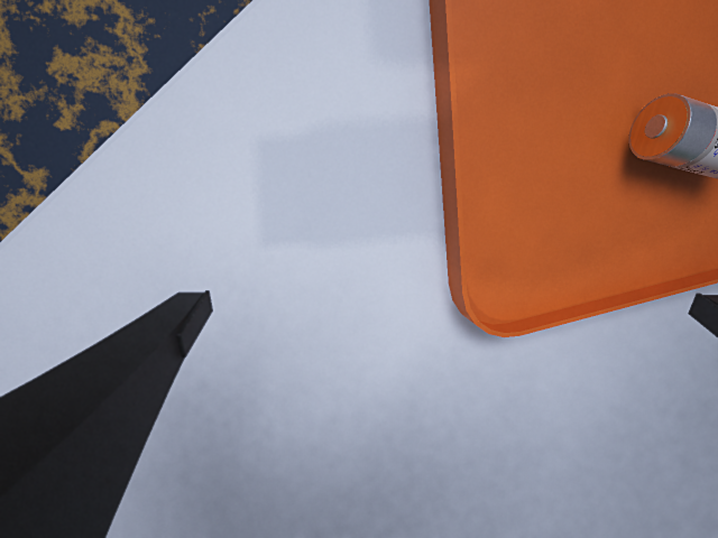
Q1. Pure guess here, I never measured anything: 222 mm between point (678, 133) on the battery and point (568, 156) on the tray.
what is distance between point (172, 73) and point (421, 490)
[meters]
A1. about 0.994 meters

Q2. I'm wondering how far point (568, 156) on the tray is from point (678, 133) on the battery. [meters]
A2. about 0.038 meters

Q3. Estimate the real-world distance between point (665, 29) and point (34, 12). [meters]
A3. about 1.089 meters

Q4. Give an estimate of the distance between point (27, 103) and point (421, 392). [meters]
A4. about 1.057 meters

